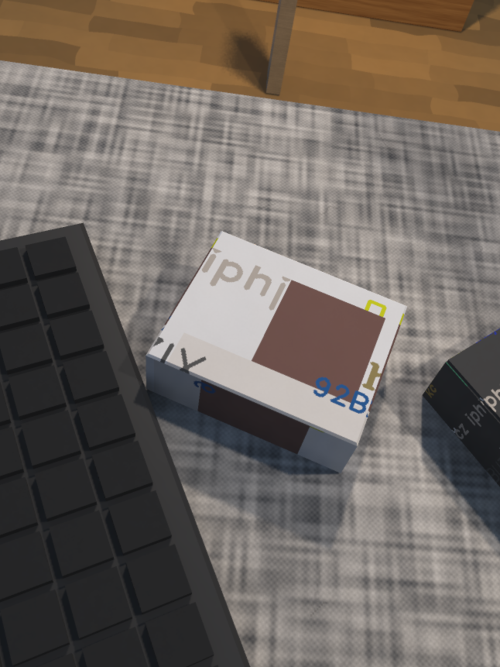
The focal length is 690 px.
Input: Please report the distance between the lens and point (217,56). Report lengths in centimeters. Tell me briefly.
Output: The z-distance from the camera to point (217,56) is 153.9 cm.
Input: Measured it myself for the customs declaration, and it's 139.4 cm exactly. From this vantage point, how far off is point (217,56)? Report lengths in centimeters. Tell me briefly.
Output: Point (217,56) is at a depth of 139.4 cm.
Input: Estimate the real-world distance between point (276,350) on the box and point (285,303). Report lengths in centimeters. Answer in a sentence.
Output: The segment joining point (276,350) on the box and point (285,303) has a length of 2 cm.
